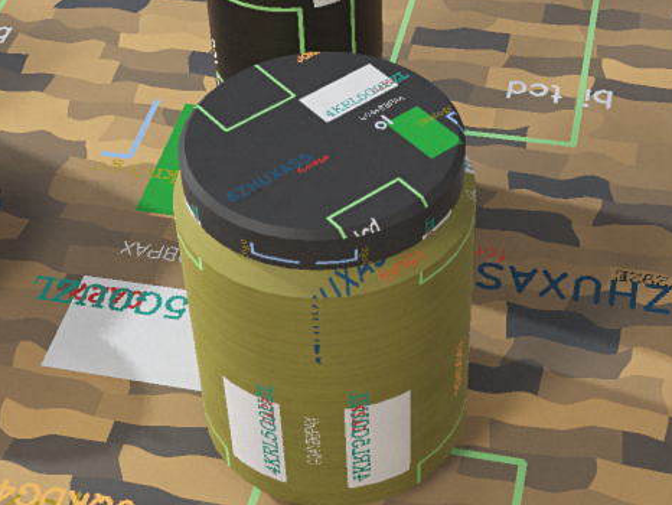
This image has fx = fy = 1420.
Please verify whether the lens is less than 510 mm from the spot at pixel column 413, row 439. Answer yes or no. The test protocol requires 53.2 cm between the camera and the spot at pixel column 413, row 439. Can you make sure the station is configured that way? yes
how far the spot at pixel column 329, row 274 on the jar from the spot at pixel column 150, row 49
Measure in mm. approx. 278 mm
